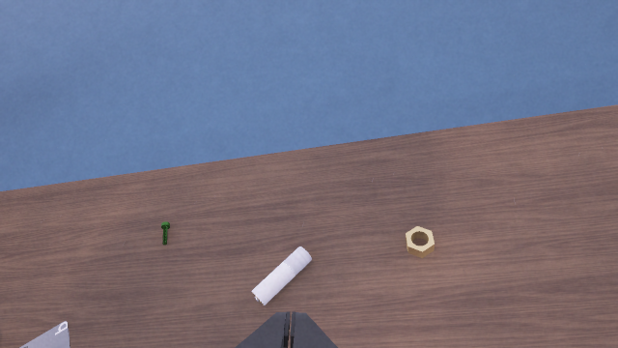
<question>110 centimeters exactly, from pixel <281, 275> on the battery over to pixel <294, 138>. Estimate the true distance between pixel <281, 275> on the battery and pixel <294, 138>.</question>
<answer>110 centimeters</answer>
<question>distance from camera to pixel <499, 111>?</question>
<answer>124.5 centimeters</answer>
